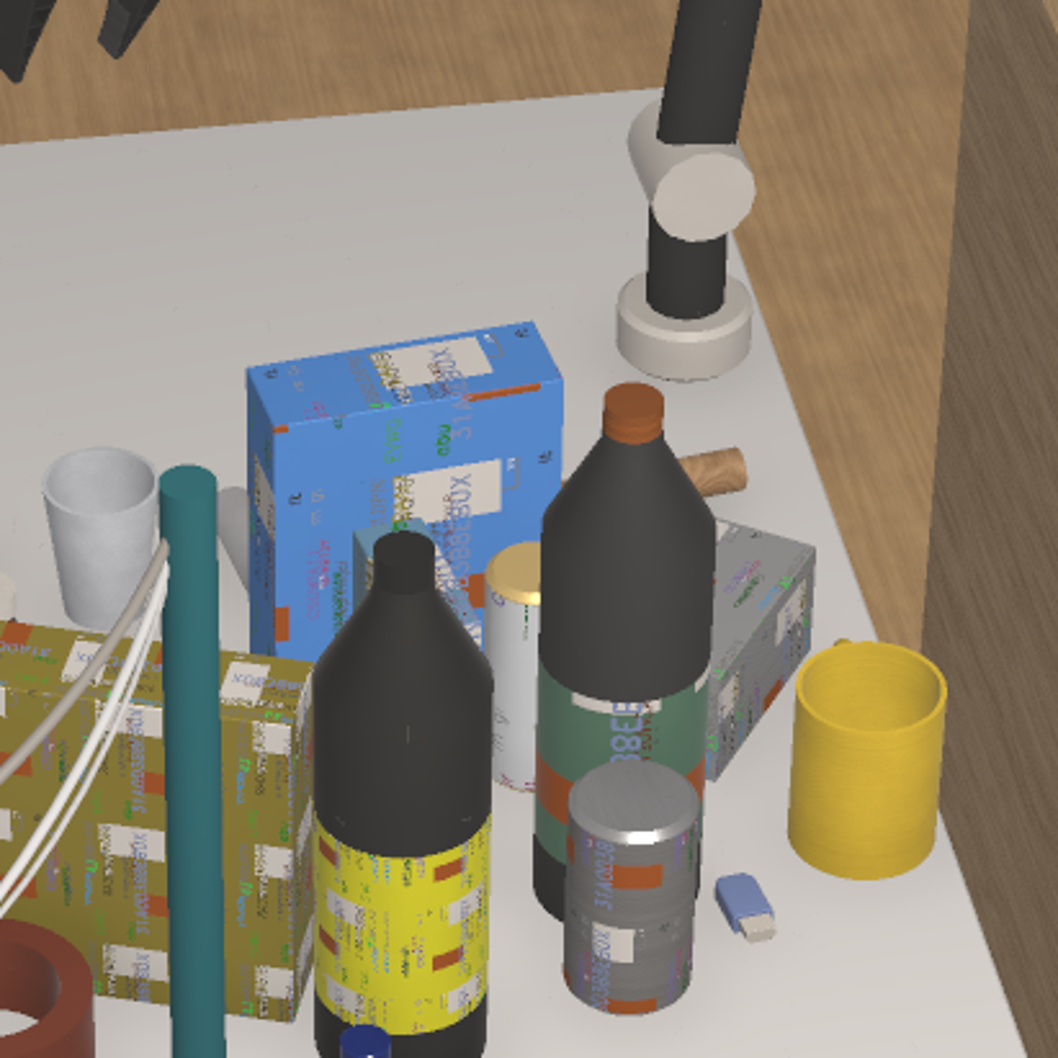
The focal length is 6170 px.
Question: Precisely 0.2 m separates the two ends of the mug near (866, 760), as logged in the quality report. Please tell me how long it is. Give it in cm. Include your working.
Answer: Physical size ≈ 20.0 cm, as given
Answer: 20.0 cm
